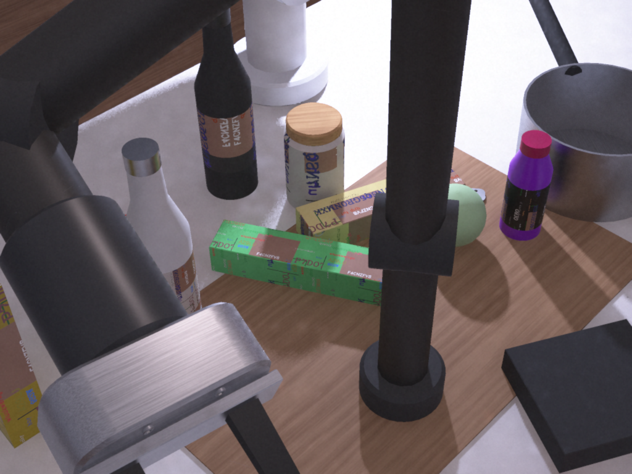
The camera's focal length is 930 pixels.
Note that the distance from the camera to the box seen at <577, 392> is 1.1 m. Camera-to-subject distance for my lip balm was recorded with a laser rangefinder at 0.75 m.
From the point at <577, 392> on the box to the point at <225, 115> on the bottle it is 0.6 m.
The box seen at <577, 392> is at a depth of 1.1 m.
